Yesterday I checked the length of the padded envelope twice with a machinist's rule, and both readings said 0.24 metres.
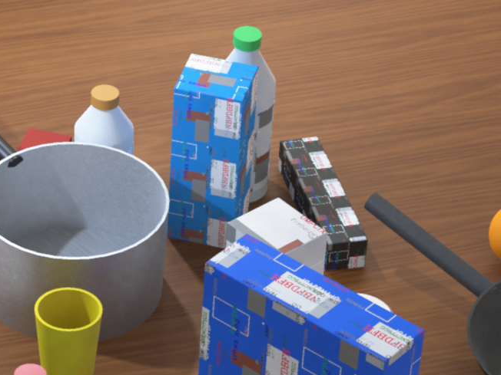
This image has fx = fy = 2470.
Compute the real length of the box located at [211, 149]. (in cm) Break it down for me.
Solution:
Distance from the camera: about 265.0 cm
Endpoints: (204, 243), (217, 59)
Apparent size = sqrt((217 - 204)^2 + (243 - 59)^2) = 184 px
Real size = distance from the camera * apparent size / focal length = 265.0 * 184 / 2470 = 19.7 cm
